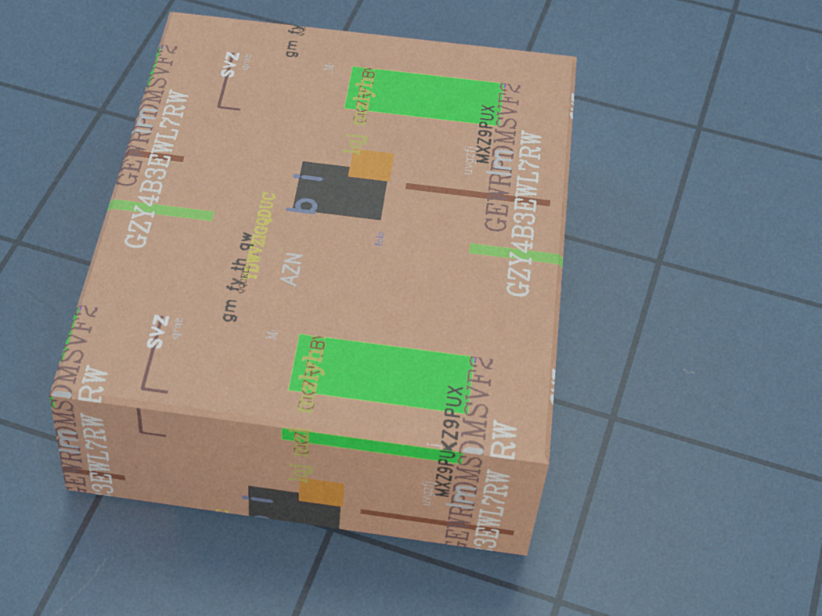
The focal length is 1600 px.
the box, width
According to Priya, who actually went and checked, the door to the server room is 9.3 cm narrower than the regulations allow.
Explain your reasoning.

Distance from the camera ≈ 25.1 cm
Edges: (98, 241), (559, 307)
Size in the image = √((559 − 98)² + (307 − 241)²) = 466 px
Physical size = distance from the camera × size in the image ÷ focal length = 25.1 × 466 ÷ 1600 = 7.3 cm
